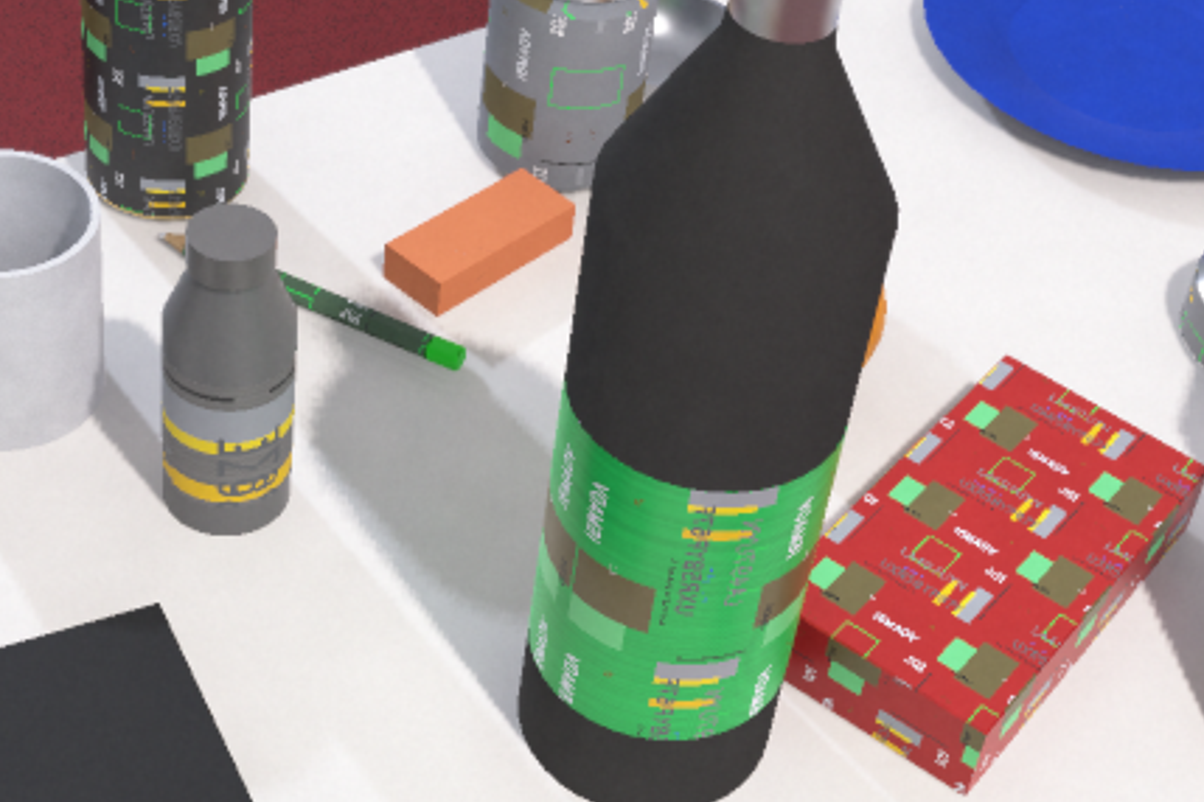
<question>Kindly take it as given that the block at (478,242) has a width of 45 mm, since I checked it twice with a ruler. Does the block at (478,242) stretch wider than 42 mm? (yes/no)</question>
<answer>Yes</answer>
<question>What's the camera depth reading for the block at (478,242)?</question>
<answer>Approximately 1197 mm</answer>
